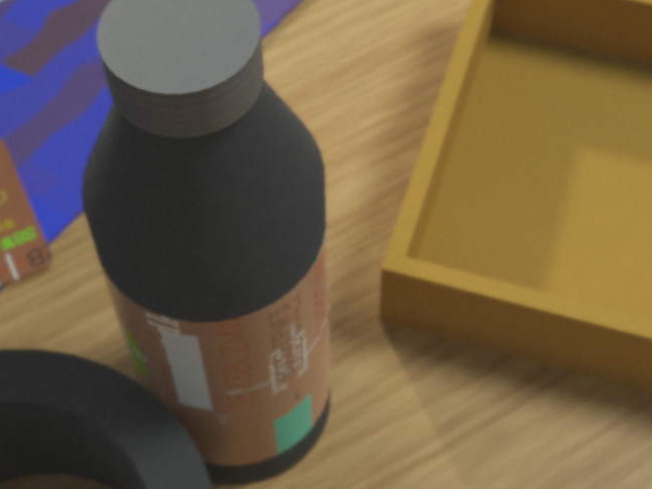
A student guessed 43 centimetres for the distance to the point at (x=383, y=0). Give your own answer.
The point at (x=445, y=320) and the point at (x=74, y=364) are 11 centimetres apart.
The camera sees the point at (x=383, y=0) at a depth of 45 centimetres.
